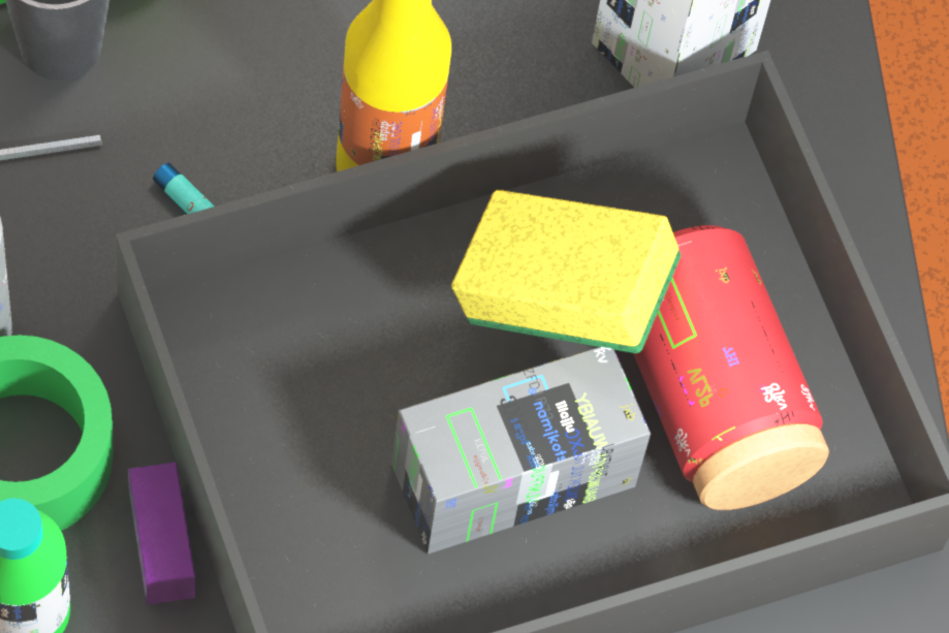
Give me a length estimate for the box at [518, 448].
14 centimetres.
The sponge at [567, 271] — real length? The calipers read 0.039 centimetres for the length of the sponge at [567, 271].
That 0.039 centimetres doesn't fit this picture. I'd estimate 12 centimetres.
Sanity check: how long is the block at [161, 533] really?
8 centimetres.
